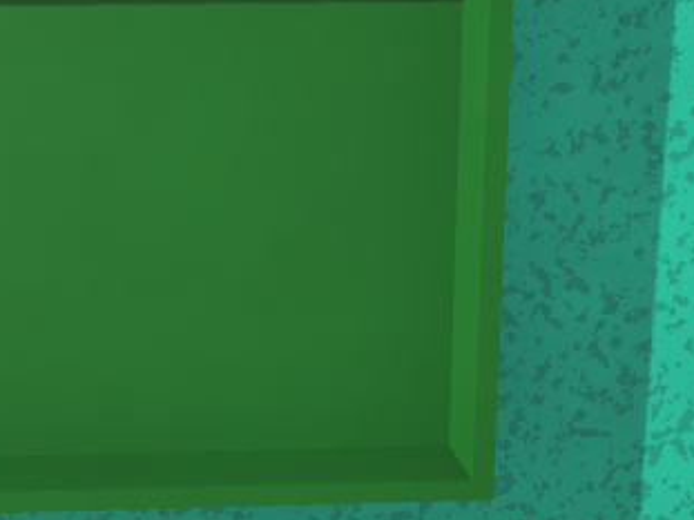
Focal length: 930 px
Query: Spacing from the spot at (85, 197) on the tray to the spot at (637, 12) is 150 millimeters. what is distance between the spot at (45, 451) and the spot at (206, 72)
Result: 111 millimeters
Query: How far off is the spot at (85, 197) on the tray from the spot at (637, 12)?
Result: 150 millimeters
